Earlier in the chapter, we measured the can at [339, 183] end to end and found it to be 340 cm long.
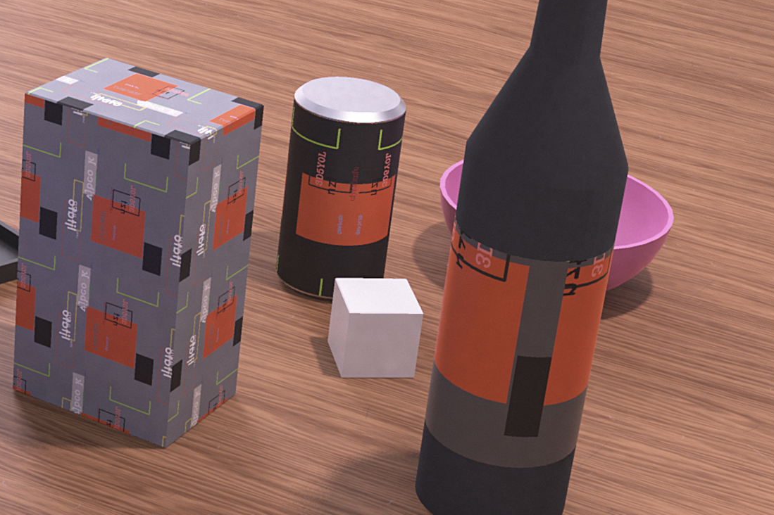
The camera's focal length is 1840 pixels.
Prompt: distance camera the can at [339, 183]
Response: Approximately 106.7 cm.

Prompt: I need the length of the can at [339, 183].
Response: Roughly 13.3 cm. The 340 cm figure must have the wrong number or unit.

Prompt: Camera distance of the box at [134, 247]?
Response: 89.9 cm or so.

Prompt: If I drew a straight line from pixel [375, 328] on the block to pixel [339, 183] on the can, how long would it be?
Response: 10.1 cm or so.

